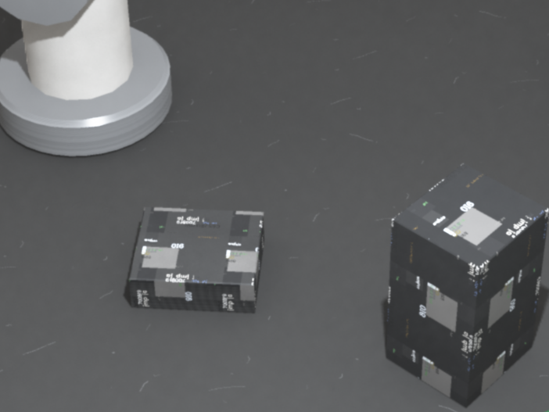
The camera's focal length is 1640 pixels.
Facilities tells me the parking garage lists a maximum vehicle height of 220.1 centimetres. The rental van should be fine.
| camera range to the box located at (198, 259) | 111.6 centimetres |
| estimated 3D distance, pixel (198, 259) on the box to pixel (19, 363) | 13.8 centimetres |
